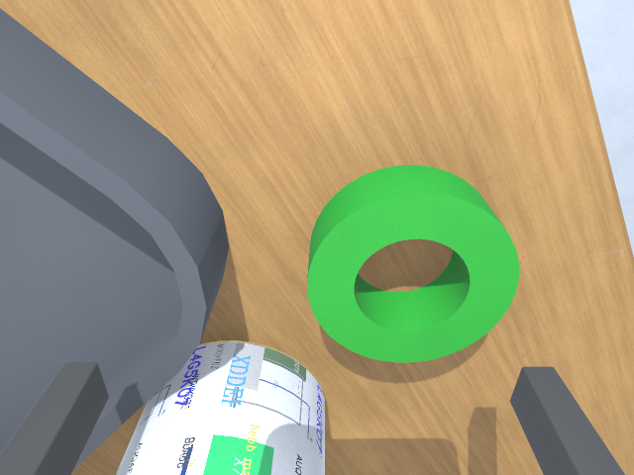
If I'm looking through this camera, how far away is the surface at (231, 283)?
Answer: 14.7 cm.
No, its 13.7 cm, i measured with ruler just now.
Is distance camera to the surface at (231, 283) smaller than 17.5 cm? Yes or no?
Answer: Yes.
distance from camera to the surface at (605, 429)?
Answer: 16.9 cm.
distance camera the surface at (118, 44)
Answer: 10.2 cm.
